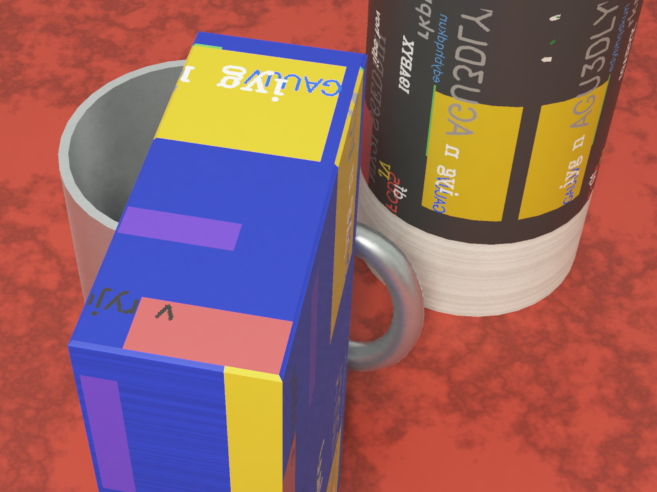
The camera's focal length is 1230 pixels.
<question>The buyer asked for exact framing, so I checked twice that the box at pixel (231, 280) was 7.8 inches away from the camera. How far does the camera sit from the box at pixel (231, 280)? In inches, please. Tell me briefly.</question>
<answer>The box at pixel (231, 280) sits 7.8 inches from the camera.</answer>
